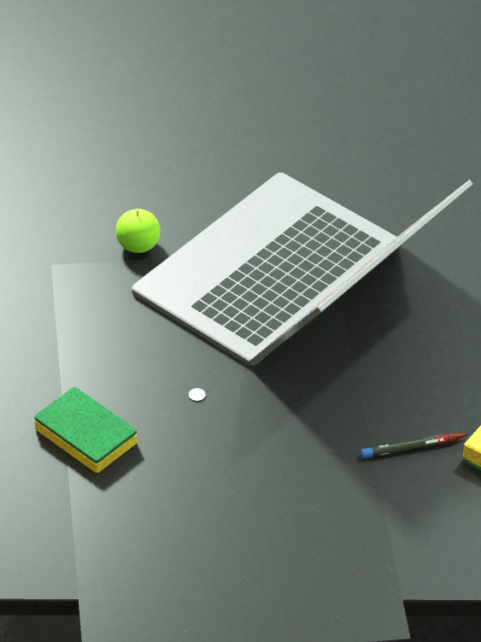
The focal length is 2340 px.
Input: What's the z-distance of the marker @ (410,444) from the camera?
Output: 2.9 meters or so.
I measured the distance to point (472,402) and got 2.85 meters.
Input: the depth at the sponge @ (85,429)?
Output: 2.77 meters from the camera.
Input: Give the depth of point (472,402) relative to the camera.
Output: It's 2.85 meters.
